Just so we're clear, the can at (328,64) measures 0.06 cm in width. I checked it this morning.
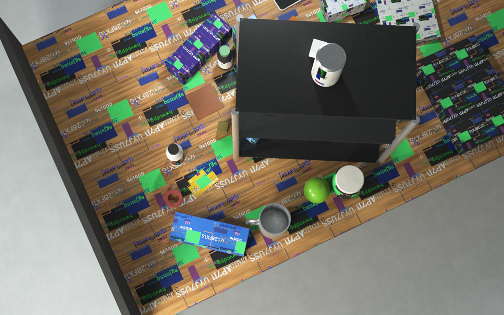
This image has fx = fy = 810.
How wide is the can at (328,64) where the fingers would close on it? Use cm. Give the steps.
0.06 cm can't be right, so I'll go by the picture.
Depth ≈ 175.1 cm
Endpoints: (314, 60), (342, 69)
Span in pixels = sqrt((342 - 314)^2 + (69 - 60)^2) = 29 px
Physical span = depth * span in pixels / focal length = 175.1 * 29 / 810 = 6.3 cm
